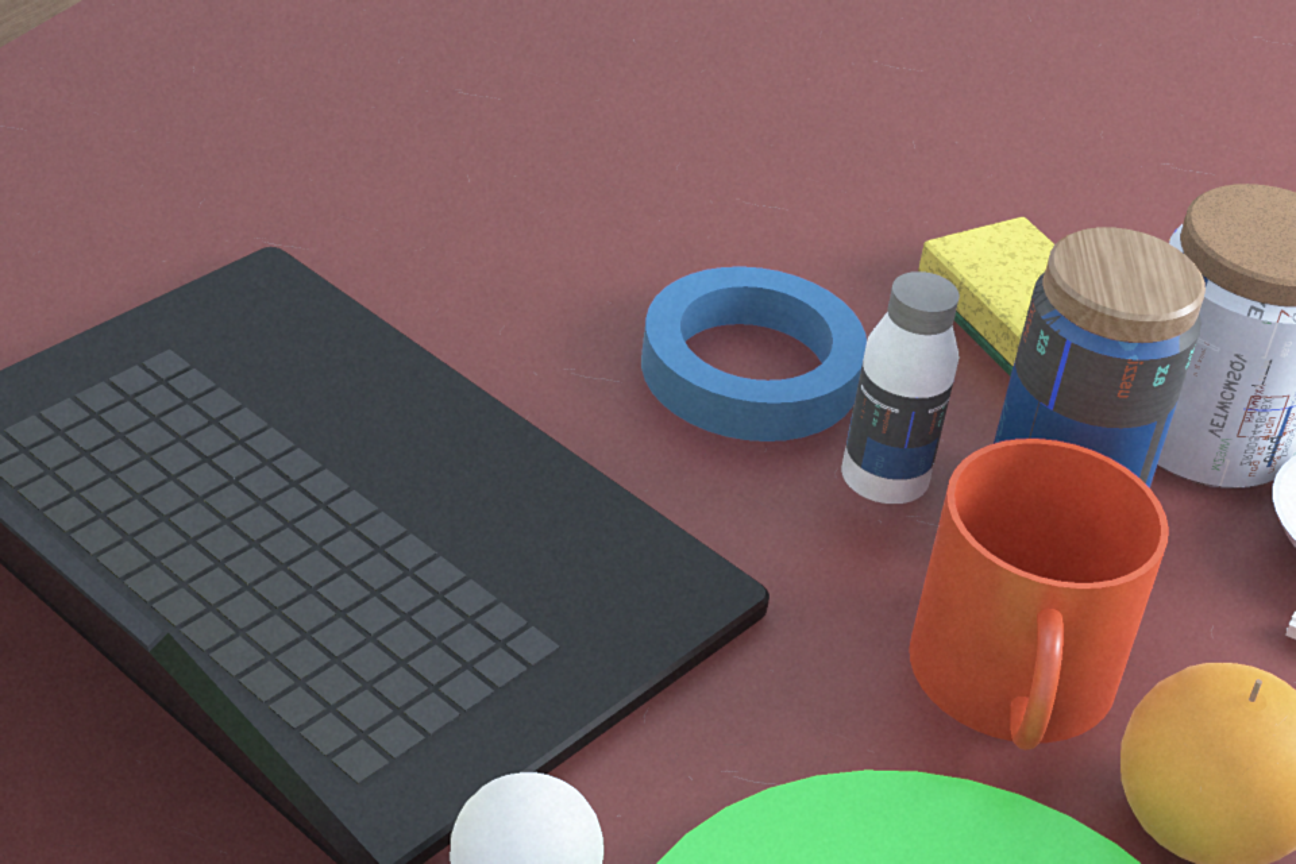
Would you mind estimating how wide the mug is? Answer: Approximately 88 mm.
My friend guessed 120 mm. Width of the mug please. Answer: I'd estimate 88 mm.
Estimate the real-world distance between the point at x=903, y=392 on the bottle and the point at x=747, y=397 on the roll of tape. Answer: I get 87 mm.
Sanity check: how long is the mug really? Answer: close to 127 mm
